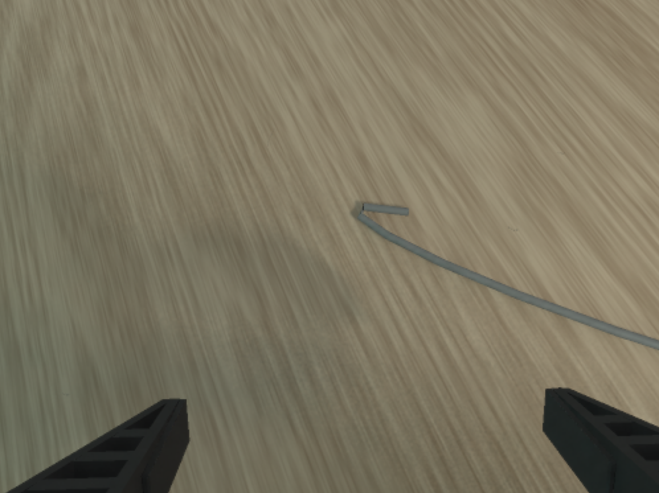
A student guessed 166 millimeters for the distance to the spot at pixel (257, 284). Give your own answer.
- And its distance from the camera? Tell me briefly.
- The spot at pixel (257, 284) sits 176 millimeters from the camera.
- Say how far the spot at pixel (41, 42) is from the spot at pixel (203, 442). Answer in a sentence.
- The 3D distance between the spot at pixel (41, 42) and the spot at pixel (203, 442) comes to 216 millimeters.
